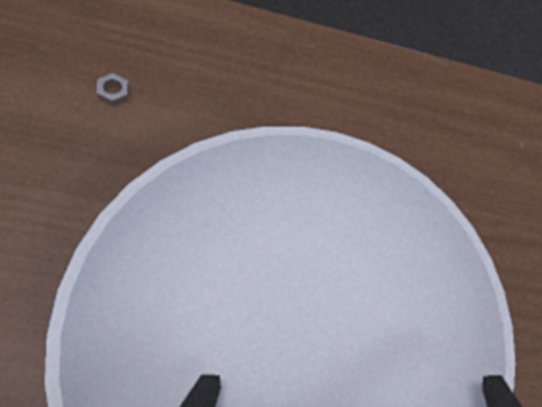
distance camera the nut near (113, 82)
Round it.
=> 0.21 metres
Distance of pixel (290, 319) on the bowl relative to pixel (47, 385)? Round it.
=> 0.07 metres
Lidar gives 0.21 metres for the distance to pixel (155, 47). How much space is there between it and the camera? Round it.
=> 0.21 metres
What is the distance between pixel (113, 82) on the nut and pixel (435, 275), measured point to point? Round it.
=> 0.12 metres
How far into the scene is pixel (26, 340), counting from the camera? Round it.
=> 0.17 metres
